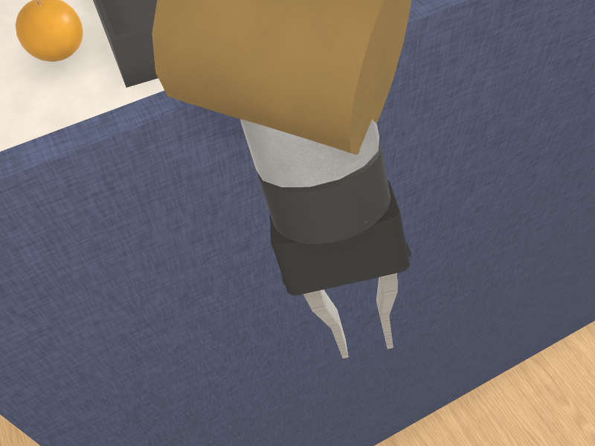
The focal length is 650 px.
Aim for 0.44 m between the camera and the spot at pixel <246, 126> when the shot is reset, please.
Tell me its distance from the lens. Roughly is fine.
0.35 m

